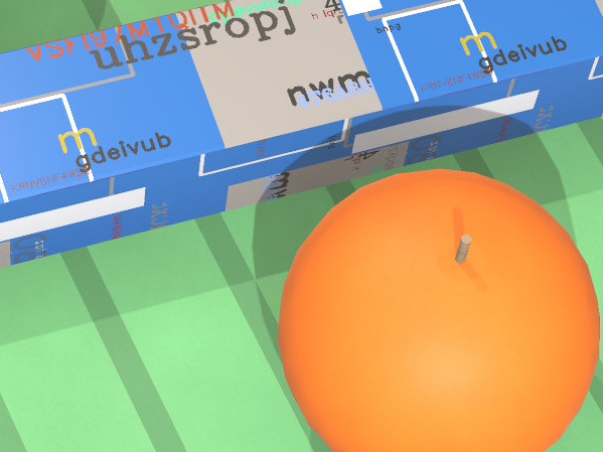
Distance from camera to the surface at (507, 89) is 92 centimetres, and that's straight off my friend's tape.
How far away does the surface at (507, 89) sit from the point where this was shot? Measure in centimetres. 92
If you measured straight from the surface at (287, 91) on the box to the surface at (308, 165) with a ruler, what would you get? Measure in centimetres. 3.4
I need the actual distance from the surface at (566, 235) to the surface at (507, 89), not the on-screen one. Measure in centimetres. 9.2
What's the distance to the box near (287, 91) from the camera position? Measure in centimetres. 90.1
